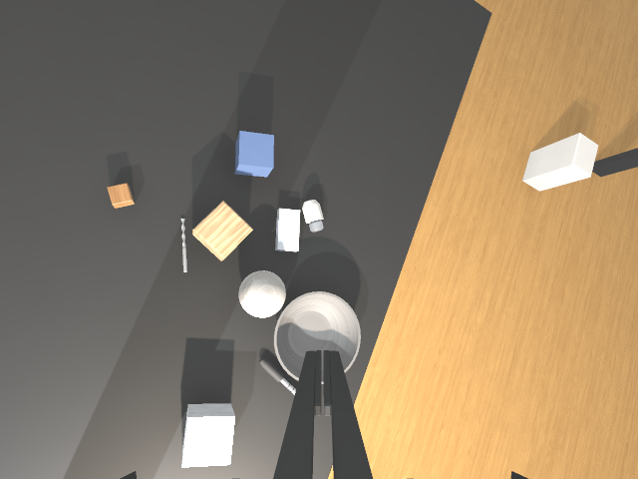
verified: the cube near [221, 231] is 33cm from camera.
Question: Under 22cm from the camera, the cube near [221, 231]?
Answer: No.

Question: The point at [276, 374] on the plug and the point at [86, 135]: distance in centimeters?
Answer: 27

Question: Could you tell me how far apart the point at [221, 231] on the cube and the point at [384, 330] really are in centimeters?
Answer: 73.4

